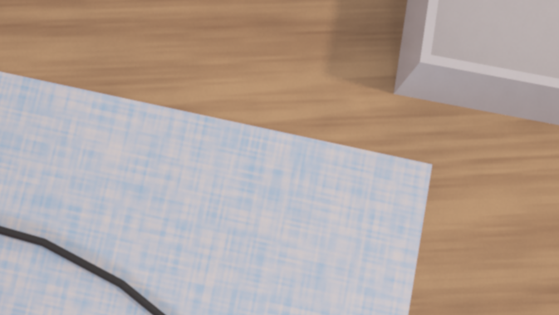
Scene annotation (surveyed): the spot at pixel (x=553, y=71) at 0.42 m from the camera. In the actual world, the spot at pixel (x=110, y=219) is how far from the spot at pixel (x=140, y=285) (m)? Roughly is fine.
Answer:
0.03
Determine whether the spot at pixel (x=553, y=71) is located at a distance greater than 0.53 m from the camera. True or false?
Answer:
False
